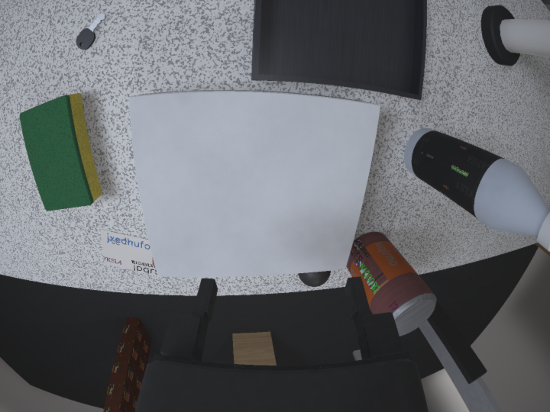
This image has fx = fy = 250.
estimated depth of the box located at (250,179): 19.1 cm
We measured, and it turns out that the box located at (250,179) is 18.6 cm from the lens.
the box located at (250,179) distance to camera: 18.6 cm
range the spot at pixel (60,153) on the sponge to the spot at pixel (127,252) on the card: 13.7 cm
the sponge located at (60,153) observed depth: 17 cm
